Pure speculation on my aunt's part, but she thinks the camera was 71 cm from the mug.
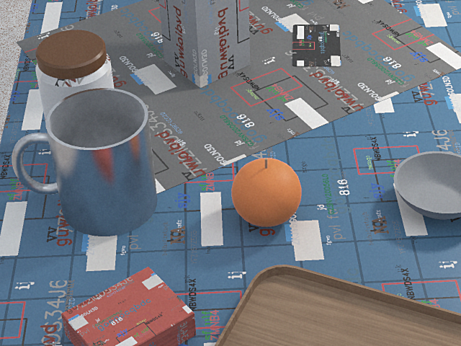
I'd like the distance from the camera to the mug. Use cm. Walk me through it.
True size ~ 12.6 cm
Edges: (14, 171), (152, 157)
Apparent size = sqrt((152 - 14)**2 + (171 - 157)**2) = 139 px
Focal length ~ 990 px
Distance = focal length * true size / apparent size = 990 * 12.6 / 139 = 89.7 cm
